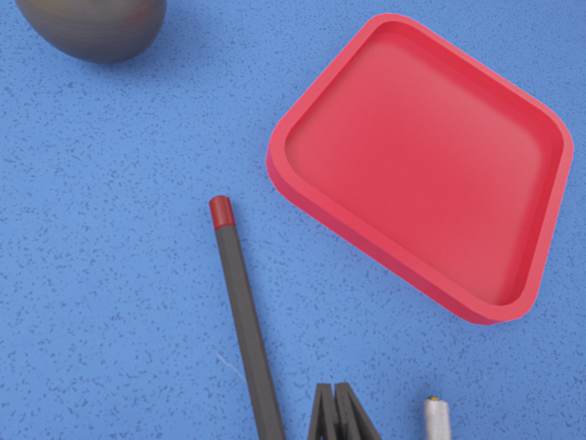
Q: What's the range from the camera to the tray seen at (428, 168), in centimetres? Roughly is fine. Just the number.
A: 19
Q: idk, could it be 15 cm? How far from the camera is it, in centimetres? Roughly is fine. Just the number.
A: 19
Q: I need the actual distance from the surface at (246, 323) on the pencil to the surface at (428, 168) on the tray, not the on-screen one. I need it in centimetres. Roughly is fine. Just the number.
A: 12
